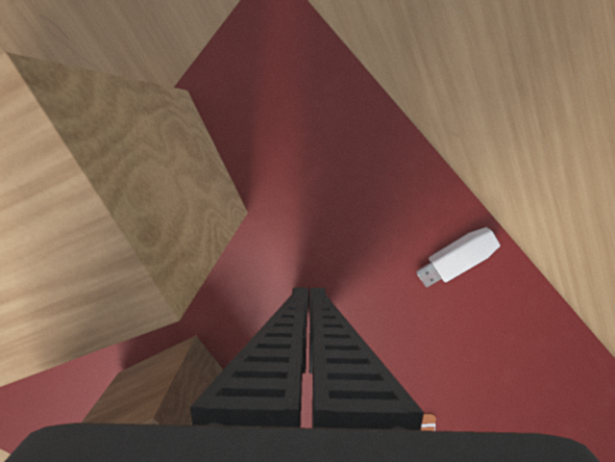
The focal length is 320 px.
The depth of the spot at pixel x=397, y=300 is 5.2 inches.
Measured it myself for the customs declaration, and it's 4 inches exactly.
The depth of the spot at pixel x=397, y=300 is 4 inches.
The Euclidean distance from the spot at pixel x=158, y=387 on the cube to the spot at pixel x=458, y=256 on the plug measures 3.6 inches.
